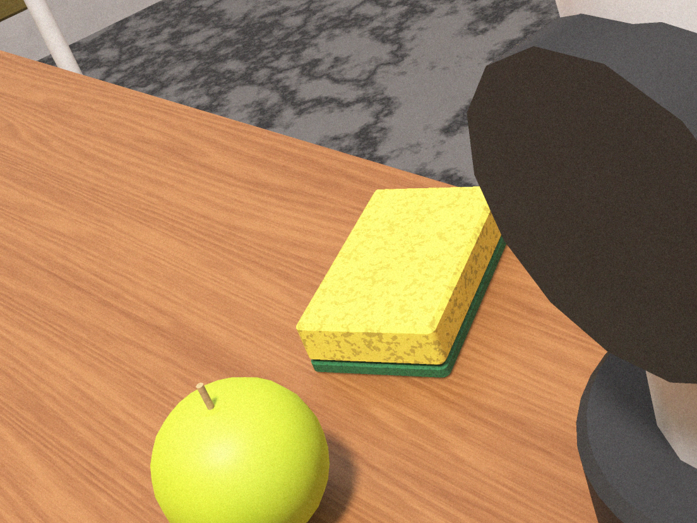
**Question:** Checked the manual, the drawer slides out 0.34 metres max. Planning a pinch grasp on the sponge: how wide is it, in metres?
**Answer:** ~0.064 metres.

